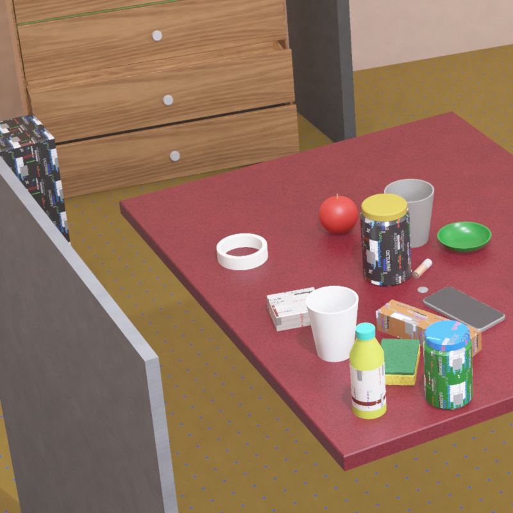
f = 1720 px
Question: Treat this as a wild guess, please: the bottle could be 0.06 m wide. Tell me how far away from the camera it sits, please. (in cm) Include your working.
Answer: Physical size ≈ 5.3 cm
Opposite edges: (350, 371), (384, 370)
Size in the image = √((384 - 350)² + (371 - 370)²) = 34 px
Depth = focal length · physical size / size in the image = 1720 · 5.3 / 34 = 268.1 cm
